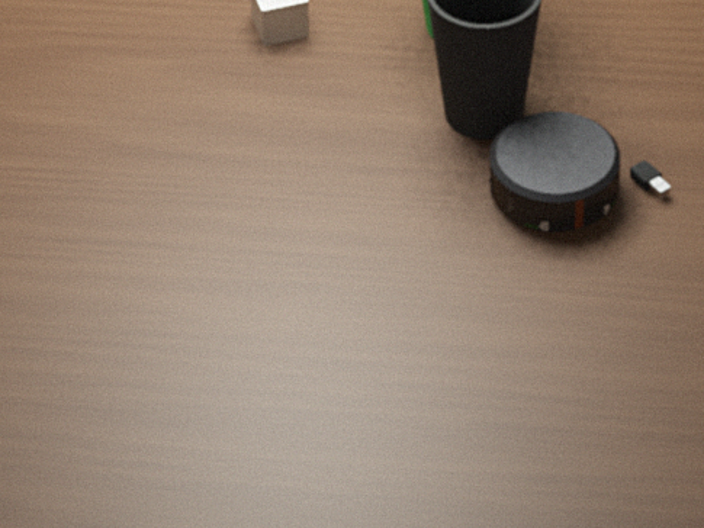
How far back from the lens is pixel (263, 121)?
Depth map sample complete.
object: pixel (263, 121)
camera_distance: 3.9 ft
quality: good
3.9 ft
